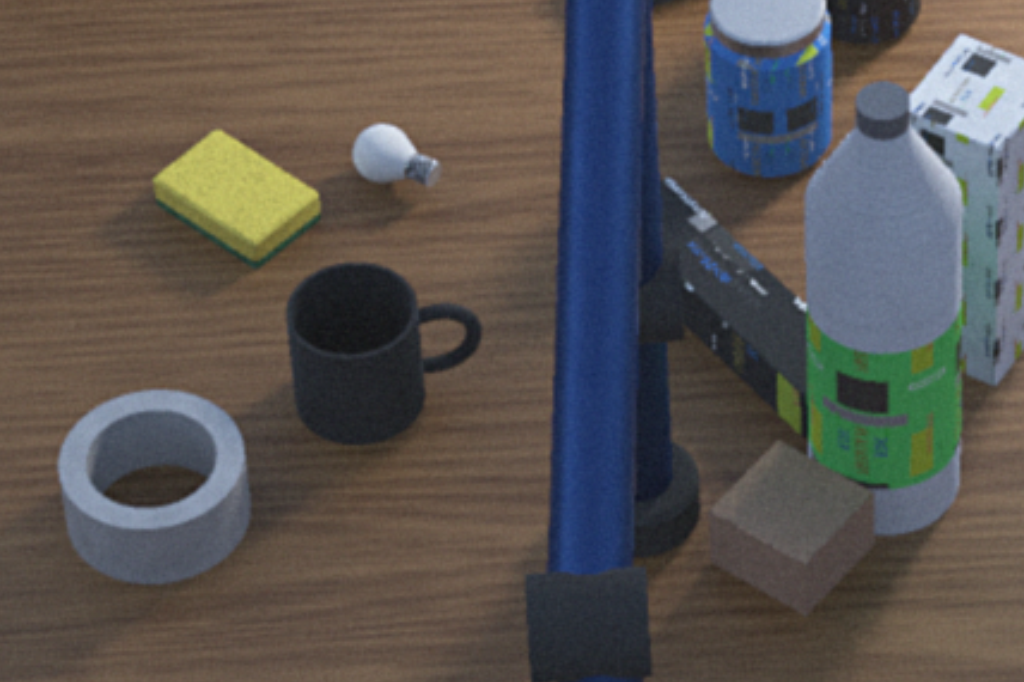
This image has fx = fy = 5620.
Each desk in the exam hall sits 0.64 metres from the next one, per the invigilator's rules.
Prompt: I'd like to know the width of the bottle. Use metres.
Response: ~0.09 metres

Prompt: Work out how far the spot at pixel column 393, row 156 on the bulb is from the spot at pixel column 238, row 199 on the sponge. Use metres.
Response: ~0.1 metres

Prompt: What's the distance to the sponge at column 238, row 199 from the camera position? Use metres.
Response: ~3.43 metres

